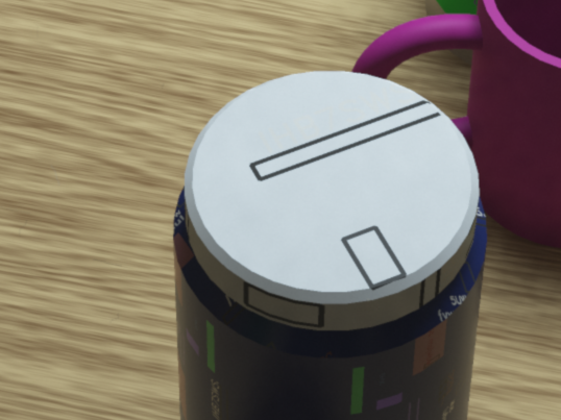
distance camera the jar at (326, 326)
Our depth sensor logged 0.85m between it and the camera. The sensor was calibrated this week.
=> 0.85m
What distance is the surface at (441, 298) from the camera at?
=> 0.865m
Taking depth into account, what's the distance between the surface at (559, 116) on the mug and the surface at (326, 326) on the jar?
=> 0.194m
